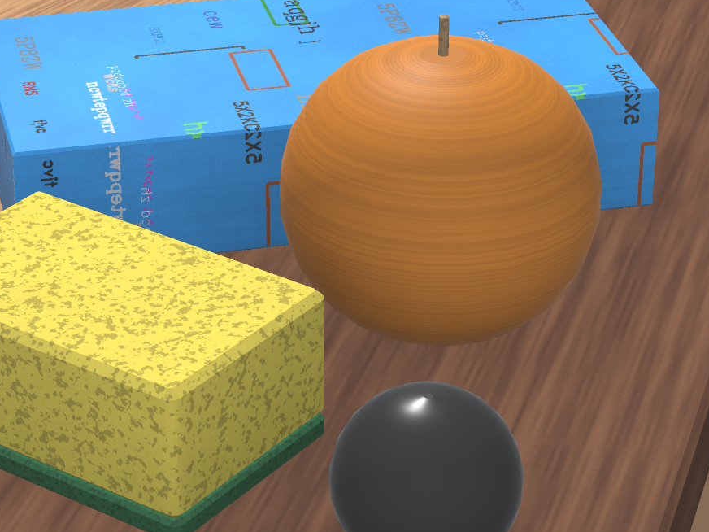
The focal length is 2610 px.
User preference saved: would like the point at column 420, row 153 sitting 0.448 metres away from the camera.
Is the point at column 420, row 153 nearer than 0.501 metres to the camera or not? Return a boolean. false
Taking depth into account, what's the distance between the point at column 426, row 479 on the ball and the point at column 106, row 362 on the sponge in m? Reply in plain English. Approximately 0.079 metres.
